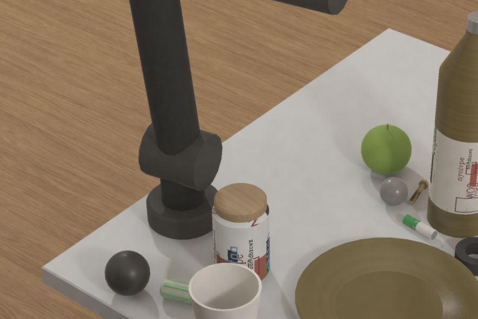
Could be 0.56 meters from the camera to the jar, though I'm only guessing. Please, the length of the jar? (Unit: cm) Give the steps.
Distance ≈ 159.6 cm
Edge pixels: (240, 183), (241, 264)
Size in the image = √((241 - 240)² + (264 - 183)²) = 81 px
Focal length ≈ 1280 px
Actual size = distance · size in the image / focal length = 159.6 · 81 / 1280 = 10.1 cm
